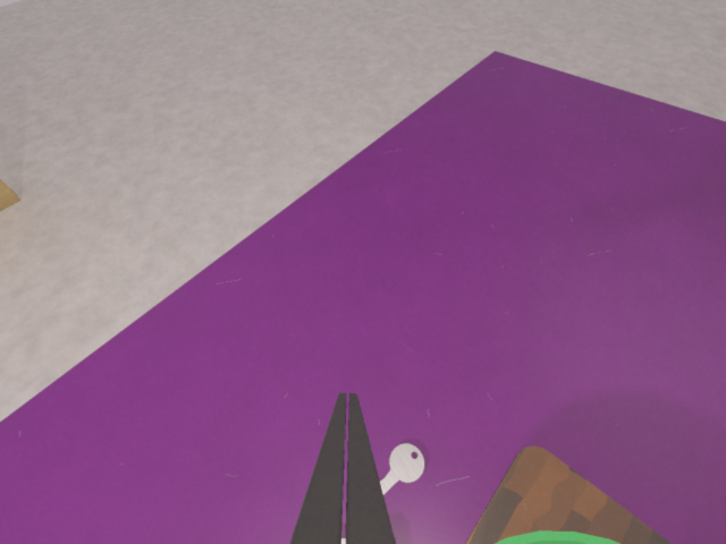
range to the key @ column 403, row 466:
8.3 inches
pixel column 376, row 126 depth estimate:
66.8 inches
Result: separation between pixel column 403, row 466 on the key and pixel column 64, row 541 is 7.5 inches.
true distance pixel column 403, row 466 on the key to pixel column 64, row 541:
7.5 inches
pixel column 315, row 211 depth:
13.2 inches
